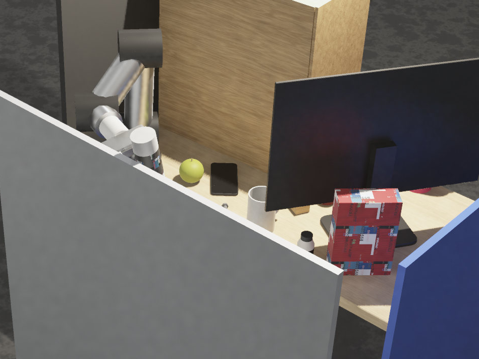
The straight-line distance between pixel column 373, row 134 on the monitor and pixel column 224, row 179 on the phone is 1.7 ft.
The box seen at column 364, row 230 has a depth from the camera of 8.5 ft.
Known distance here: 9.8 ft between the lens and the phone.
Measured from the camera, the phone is 9.8 ft away.
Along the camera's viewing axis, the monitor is 8.6 ft out.
